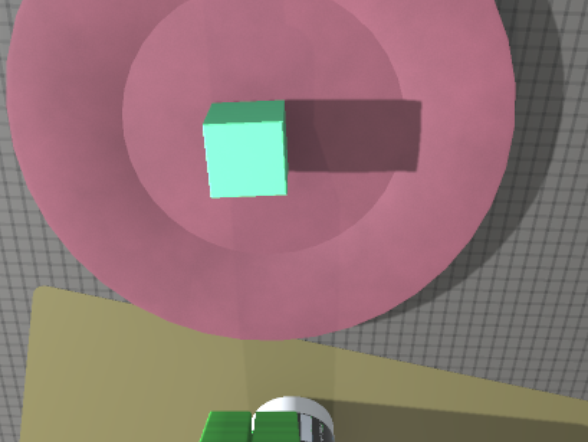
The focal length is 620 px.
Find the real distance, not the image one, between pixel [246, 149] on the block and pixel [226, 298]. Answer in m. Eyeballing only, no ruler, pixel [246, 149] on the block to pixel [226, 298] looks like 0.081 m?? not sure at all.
~0.112 m.
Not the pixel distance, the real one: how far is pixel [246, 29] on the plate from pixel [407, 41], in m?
~0.081 m.
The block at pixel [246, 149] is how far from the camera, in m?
~0.298 m.
